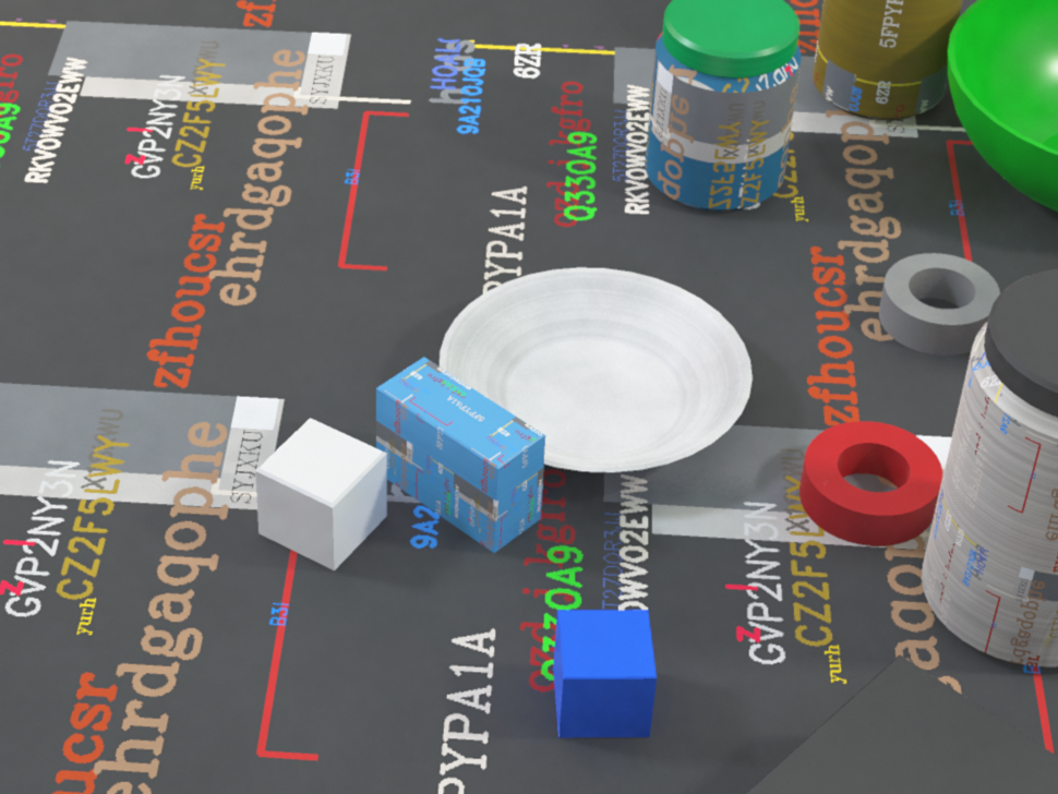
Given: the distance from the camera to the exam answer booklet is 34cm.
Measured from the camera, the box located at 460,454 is 96cm away.
